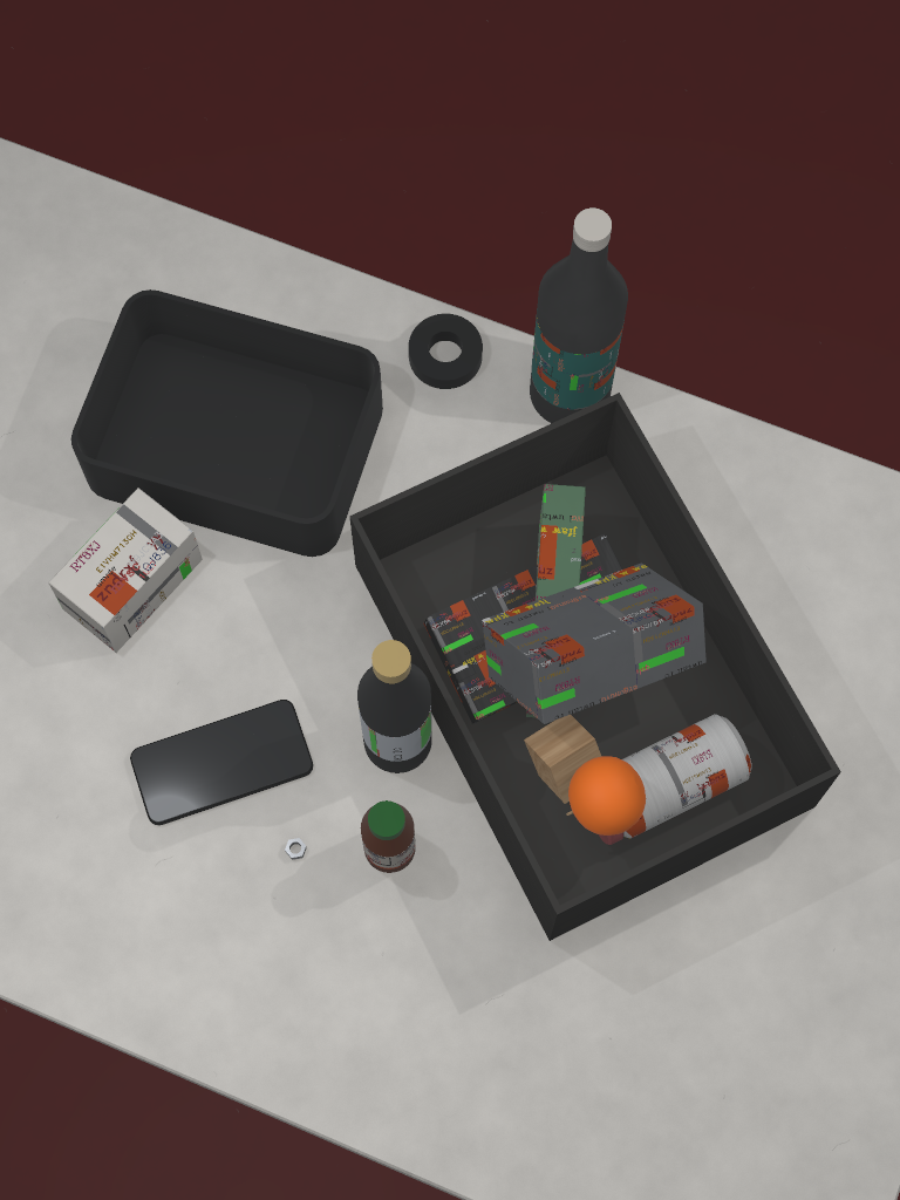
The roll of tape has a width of 0.2 feet.
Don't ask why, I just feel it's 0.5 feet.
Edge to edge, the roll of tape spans 0.2 feet.
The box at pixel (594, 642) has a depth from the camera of 5.2 feet.
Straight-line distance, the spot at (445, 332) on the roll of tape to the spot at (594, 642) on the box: 1.3 feet.
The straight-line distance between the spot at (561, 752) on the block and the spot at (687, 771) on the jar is 0.4 feet.
